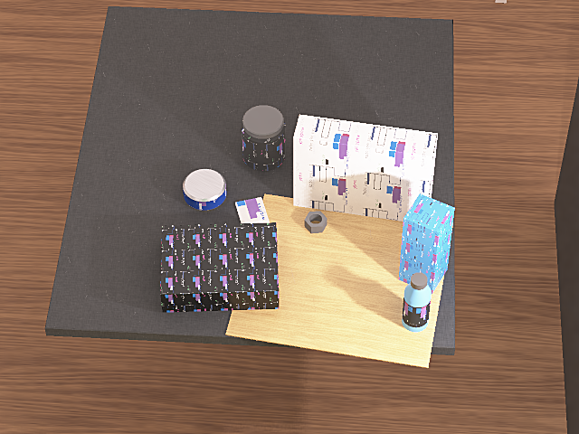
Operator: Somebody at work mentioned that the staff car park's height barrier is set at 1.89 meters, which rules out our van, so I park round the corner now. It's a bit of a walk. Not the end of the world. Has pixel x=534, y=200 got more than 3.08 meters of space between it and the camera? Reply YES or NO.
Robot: YES
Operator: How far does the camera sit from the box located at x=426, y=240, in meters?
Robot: Approximately 2.83 meters.
